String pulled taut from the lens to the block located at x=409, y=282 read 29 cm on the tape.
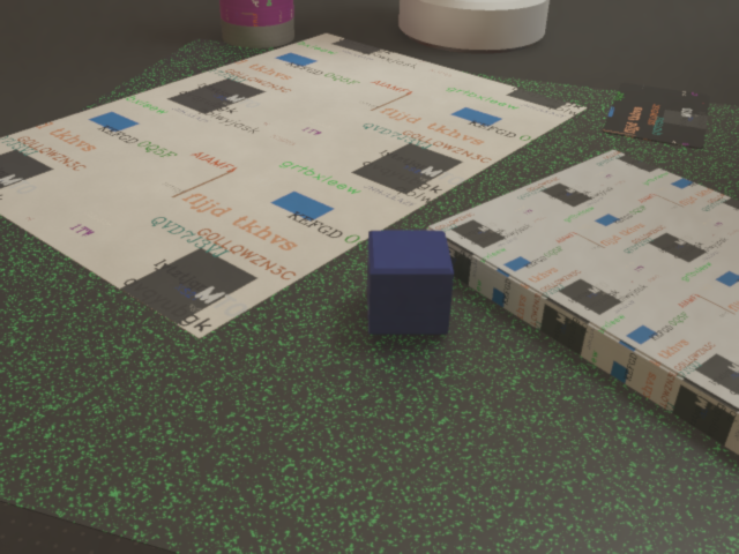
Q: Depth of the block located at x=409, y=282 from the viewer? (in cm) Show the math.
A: Distance = 29.0 cm (from the question)
Answer: 29.0 cm
